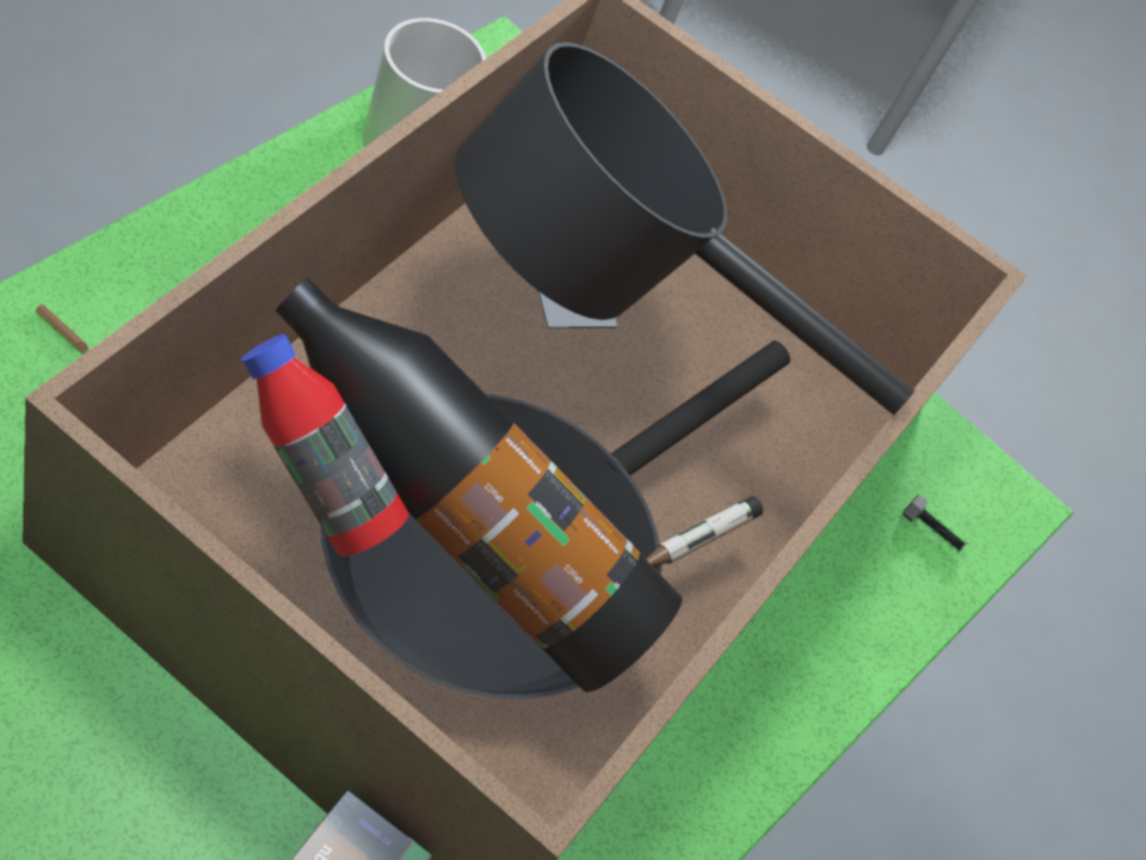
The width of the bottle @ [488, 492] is 8.5cm.
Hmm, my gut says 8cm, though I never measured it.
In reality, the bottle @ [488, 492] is 8.5cm wide.
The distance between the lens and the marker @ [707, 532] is 113.6cm.
